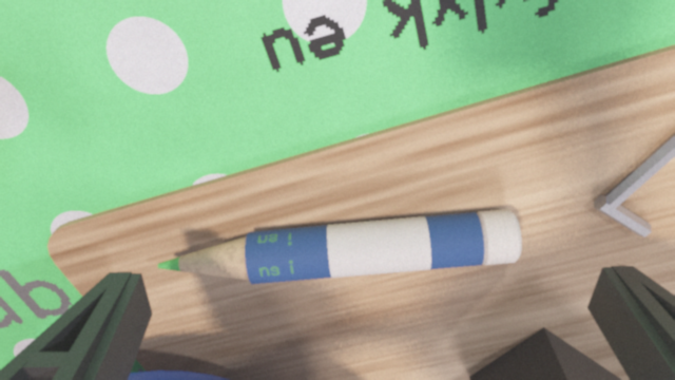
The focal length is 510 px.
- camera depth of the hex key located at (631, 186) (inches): 5
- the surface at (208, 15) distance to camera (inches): 4
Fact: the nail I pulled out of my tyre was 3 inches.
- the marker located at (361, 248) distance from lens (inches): 5
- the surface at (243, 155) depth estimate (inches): 5
